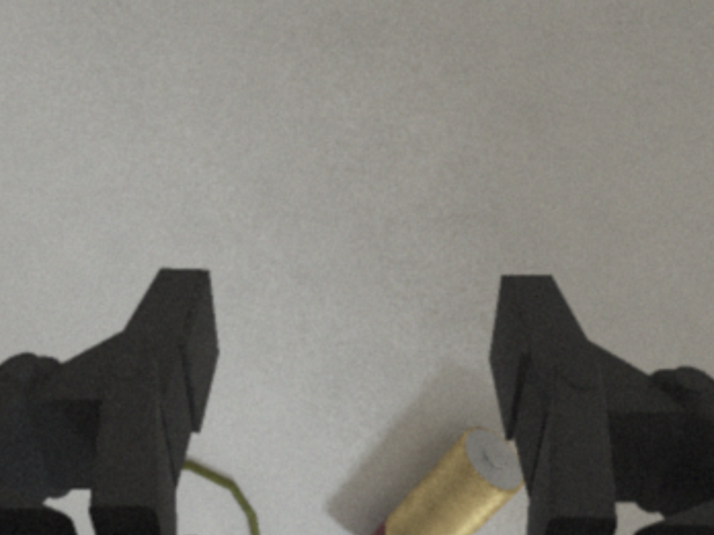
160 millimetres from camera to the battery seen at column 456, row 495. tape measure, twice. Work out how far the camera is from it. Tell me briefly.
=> The battery seen at column 456, row 495 is at a depth of 160 millimetres.
